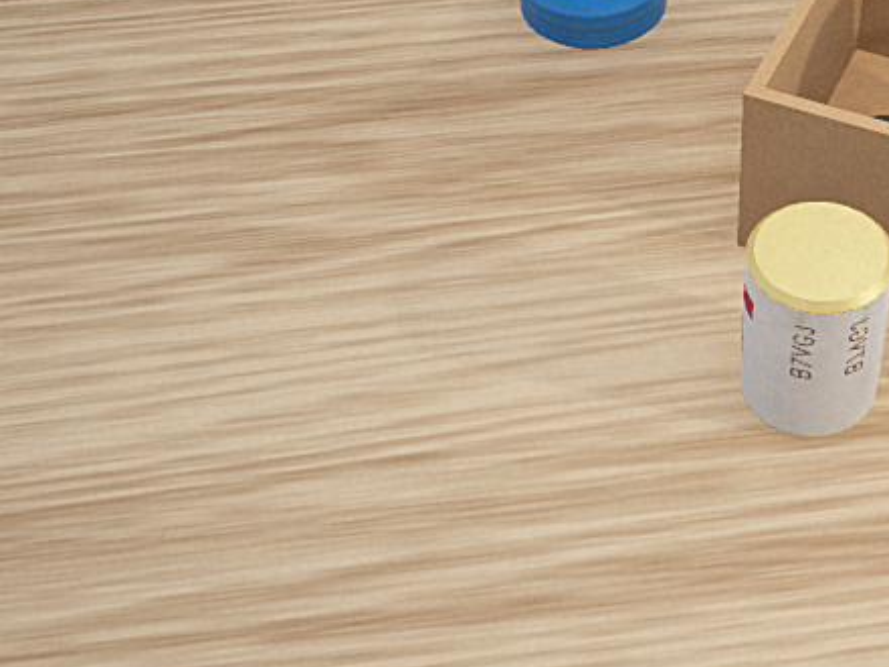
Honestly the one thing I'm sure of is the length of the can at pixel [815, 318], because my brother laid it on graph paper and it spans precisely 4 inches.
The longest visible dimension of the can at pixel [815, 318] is 4 inches.
